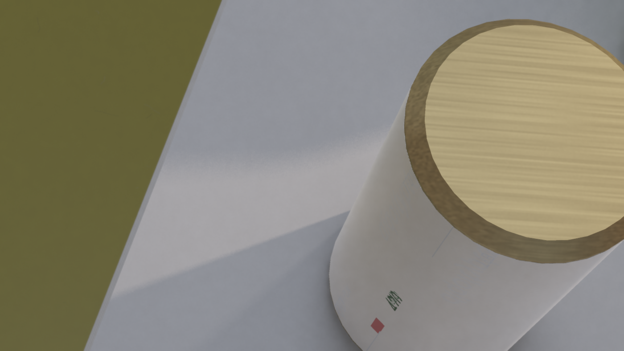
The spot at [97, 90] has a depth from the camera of 1207 mm.
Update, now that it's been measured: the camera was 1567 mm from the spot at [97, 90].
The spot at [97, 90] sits 1567 mm from the camera.
